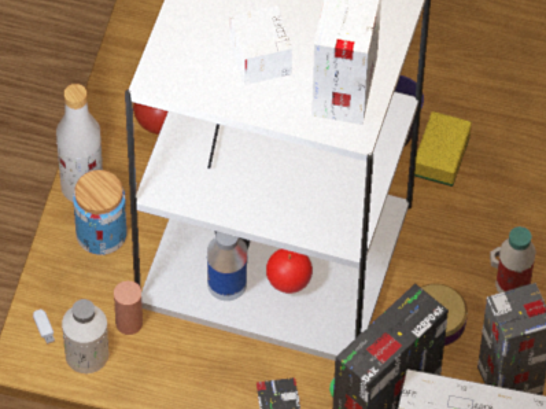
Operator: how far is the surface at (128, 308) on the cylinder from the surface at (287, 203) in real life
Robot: 0.29 metres
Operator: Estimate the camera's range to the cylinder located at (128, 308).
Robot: 4.25 metres
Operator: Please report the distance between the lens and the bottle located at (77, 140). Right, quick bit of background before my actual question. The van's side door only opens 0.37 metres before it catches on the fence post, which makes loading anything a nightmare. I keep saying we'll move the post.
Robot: 4.29 metres
